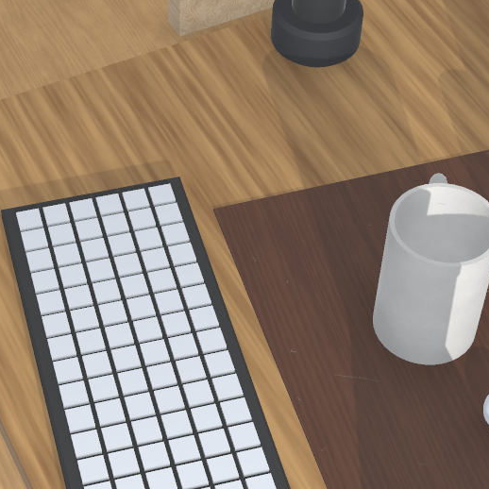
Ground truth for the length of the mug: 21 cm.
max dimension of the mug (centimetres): 21
